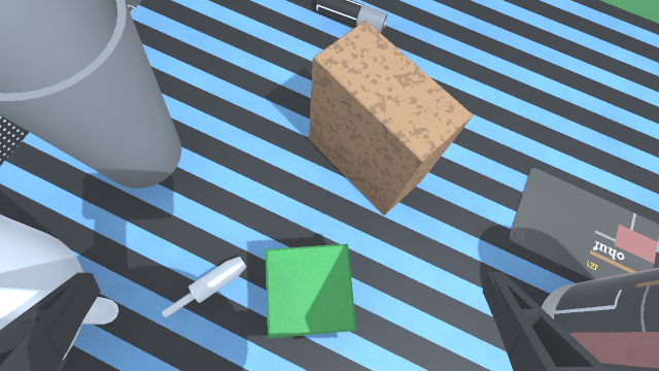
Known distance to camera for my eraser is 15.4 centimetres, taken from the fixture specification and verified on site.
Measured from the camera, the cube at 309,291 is 18.5 centimetres away.
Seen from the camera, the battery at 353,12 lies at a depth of 28 centimetres.
